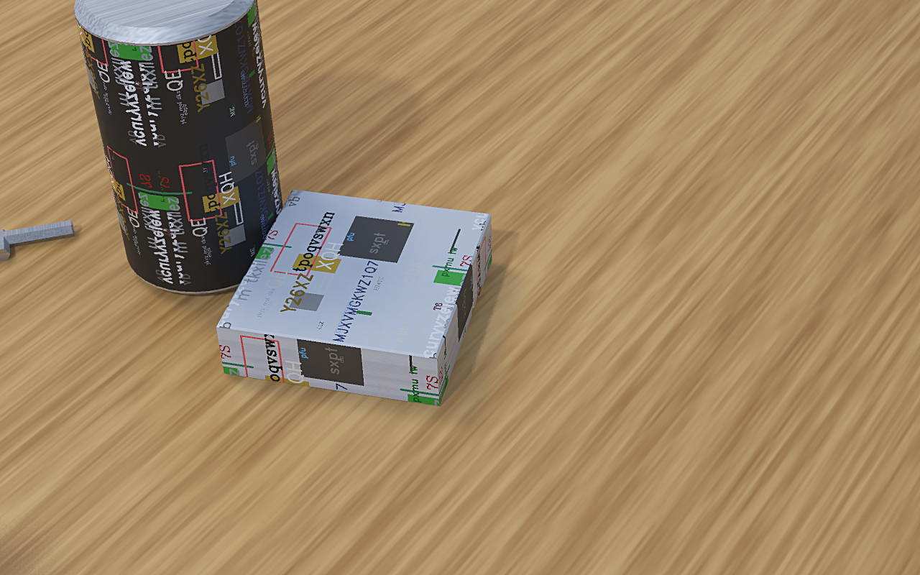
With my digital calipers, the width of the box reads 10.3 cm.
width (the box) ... 10.3 cm
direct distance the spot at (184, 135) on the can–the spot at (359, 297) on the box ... 10.2 cm
